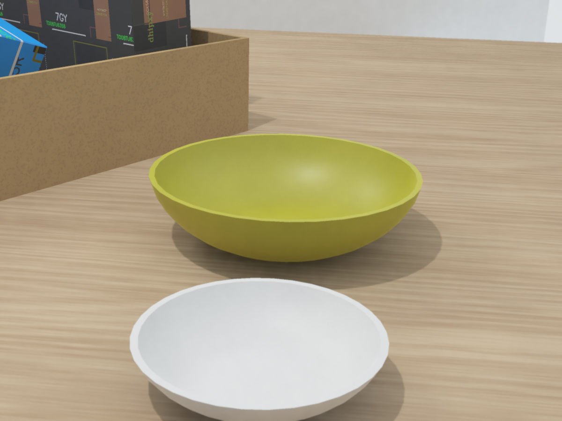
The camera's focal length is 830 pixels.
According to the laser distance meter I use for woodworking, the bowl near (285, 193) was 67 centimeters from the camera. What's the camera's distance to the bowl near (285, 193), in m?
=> 0.67 metres.
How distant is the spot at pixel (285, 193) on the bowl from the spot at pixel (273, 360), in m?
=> Around 0.246 metres.
